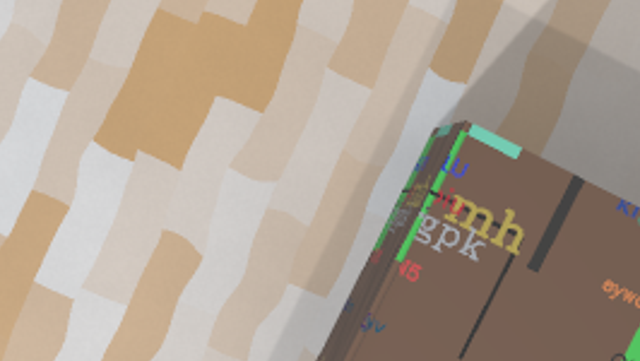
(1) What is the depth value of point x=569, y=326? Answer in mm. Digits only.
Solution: 198
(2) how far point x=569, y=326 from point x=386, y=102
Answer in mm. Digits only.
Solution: 53
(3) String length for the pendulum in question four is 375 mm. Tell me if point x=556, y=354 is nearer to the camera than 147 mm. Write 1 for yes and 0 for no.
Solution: 0
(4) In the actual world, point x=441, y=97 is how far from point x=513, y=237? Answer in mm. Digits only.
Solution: 38
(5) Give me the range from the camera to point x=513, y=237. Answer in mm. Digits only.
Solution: 198
